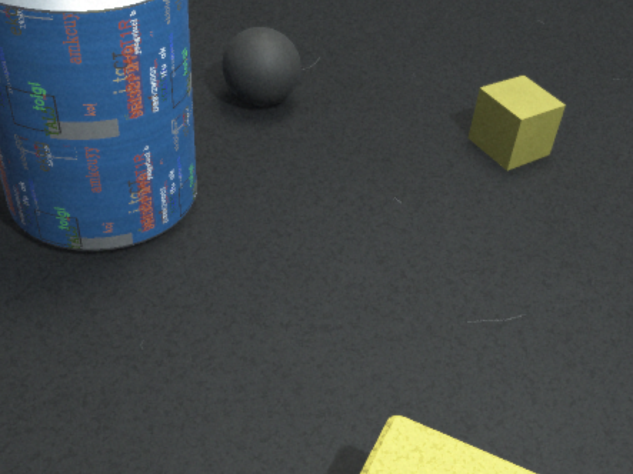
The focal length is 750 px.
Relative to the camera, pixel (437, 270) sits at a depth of 31.7 centimeters.
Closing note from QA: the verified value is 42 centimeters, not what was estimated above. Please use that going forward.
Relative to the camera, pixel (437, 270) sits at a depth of 42 centimeters.
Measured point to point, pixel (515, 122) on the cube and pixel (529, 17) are 25 centimeters apart.
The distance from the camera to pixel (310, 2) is 65.5 centimeters.
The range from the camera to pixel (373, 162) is 49.1 centimeters.
